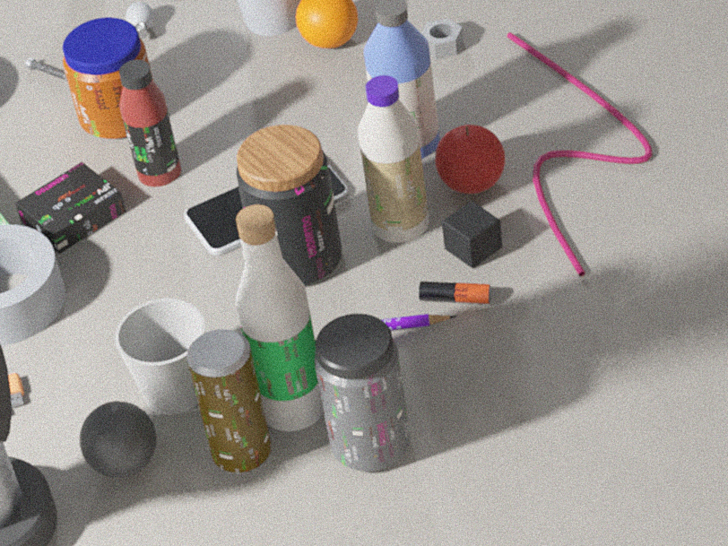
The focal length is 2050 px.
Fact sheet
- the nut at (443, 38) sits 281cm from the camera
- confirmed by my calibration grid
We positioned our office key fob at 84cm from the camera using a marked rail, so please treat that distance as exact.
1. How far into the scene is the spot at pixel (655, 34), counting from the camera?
277cm
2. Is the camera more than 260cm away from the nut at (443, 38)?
yes
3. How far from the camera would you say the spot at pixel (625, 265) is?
247cm
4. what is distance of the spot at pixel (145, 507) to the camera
228cm
